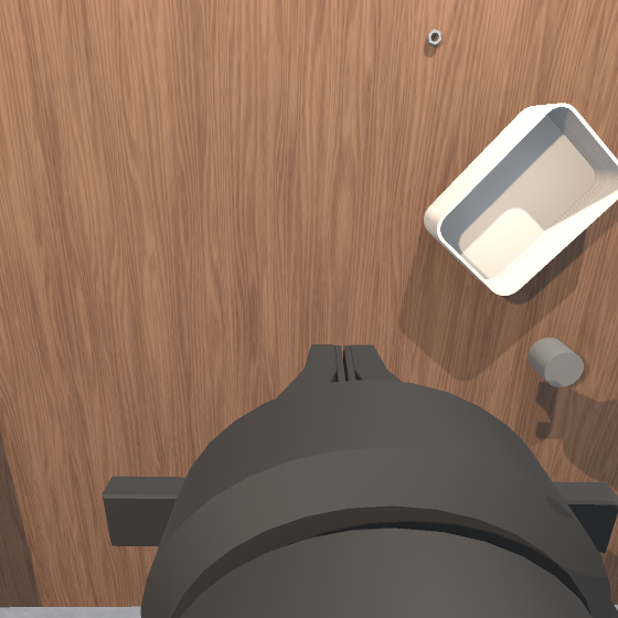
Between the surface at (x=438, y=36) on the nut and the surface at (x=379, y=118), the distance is 7.4 cm.
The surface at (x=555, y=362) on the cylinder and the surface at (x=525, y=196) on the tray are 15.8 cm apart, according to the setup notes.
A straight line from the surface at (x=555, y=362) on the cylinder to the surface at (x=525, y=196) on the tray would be 15.8 cm long.
